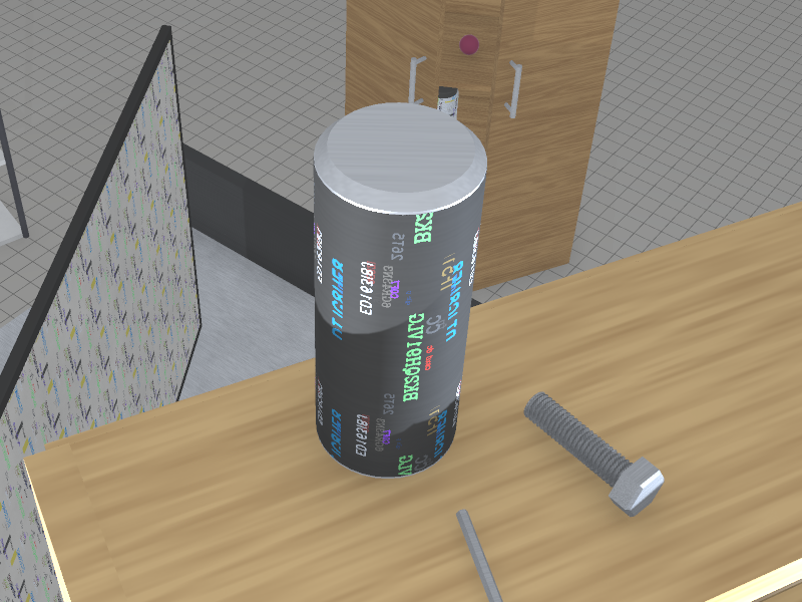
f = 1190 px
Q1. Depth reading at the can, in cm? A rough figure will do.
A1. 37cm

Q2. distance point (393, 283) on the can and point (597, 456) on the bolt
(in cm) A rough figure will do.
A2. 12cm

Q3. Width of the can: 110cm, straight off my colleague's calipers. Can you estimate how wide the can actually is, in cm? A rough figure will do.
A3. 110cm can't be right. It looks like about 5cm.

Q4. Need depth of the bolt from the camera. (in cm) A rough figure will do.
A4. 43cm

